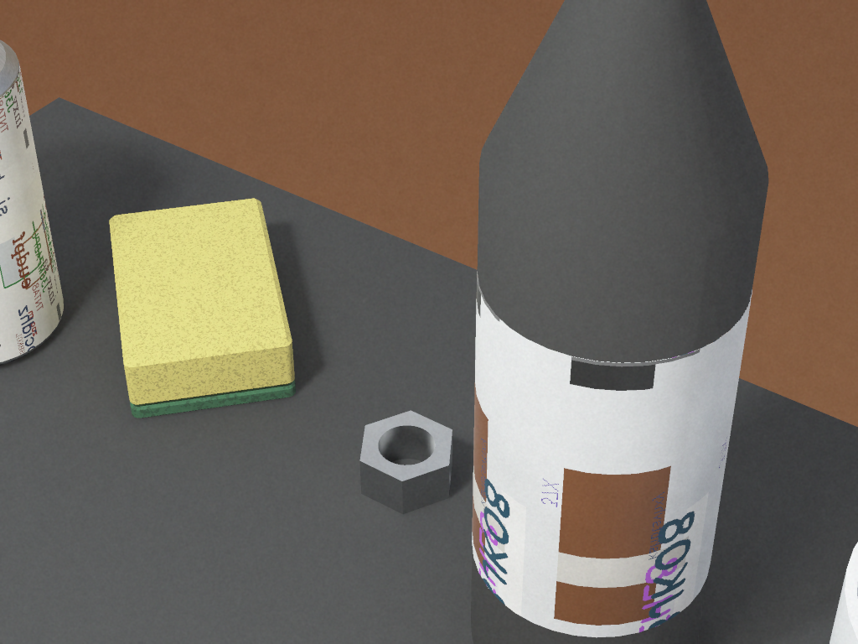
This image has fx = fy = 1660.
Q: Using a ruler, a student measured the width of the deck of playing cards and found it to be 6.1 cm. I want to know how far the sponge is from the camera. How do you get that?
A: Real size ≈ 6.3 cm
Opposite edges: (119, 317), (281, 295)
Size in the image = √((281 − 119)² + (317 − 295)²) = 163 px
Distance from the camera = focal length × real size ÷ size in the image = 1660 × 6.3 ÷ 163 = 64.2 cm
